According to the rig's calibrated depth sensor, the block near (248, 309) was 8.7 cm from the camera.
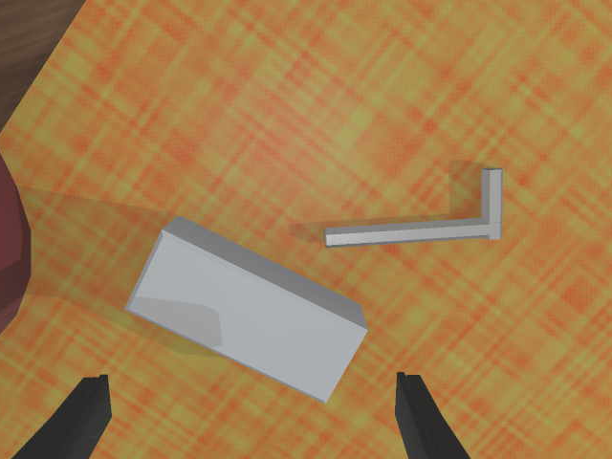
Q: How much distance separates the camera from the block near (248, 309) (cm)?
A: 8.7 cm
